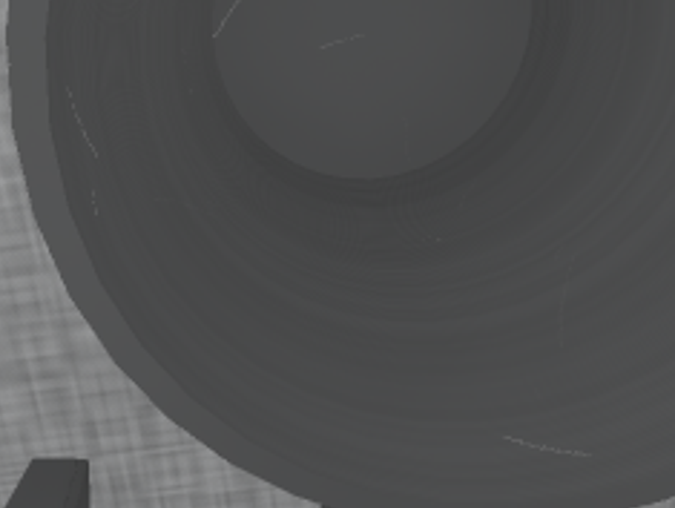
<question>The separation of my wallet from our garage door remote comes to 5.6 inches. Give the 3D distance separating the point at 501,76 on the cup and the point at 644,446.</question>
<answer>2.9 inches</answer>
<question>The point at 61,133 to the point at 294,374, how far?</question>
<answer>1.5 inches</answer>
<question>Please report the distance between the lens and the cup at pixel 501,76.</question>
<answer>5.4 inches</answer>
